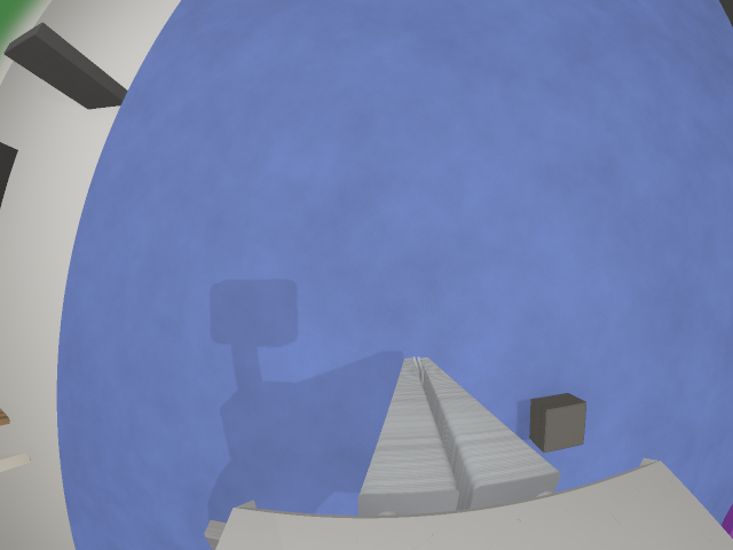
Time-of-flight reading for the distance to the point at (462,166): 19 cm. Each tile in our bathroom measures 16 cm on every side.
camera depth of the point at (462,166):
19 cm
